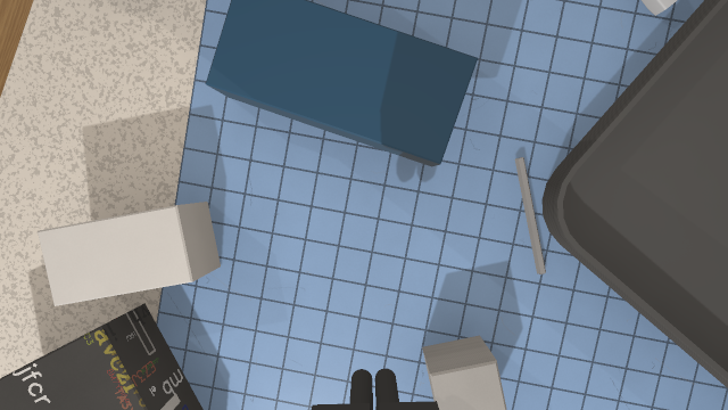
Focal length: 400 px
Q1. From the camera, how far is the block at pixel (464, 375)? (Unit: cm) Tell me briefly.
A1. Maybe 19.3 cm.

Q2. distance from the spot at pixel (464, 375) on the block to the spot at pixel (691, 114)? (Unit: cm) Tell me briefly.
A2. About 18.2 cm, straight-line.

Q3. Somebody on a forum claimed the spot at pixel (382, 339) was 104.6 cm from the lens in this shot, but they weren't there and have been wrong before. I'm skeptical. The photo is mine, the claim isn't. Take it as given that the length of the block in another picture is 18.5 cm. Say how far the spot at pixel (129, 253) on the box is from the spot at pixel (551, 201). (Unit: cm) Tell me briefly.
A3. Just about 21.3 cm.

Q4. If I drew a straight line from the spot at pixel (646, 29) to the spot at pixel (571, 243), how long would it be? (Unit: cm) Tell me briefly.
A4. Looks like 12.3 cm.

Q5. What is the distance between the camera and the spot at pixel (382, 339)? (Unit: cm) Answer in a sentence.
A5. The spot at pixel (382, 339) sits about 22.8 cm away.

